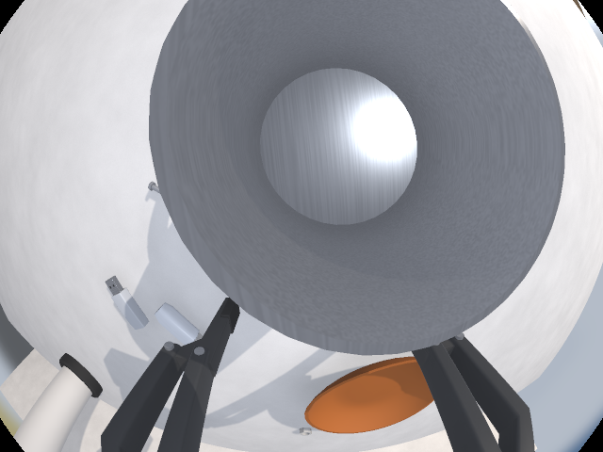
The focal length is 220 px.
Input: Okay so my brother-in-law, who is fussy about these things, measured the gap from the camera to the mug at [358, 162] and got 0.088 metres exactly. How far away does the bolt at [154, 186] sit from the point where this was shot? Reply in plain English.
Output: The depth is 0.089 metres.
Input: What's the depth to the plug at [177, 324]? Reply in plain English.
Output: It's 0.104 metres away.
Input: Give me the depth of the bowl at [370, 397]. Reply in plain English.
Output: That's 0.138 metres.
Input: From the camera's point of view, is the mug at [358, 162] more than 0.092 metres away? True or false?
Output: False.
